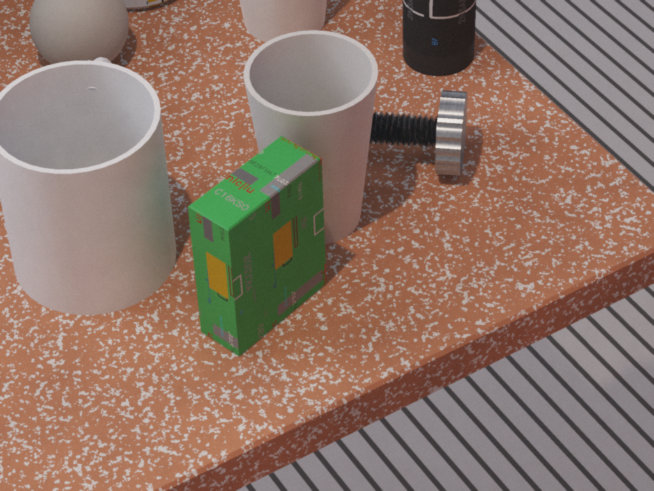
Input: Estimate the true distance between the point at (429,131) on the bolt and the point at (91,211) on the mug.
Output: 21.3 cm.
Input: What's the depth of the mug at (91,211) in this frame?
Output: 98.2 cm.
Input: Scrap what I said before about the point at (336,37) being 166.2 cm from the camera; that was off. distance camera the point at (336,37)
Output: 103.4 cm.
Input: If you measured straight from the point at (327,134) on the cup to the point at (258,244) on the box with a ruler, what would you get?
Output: 7.3 cm.
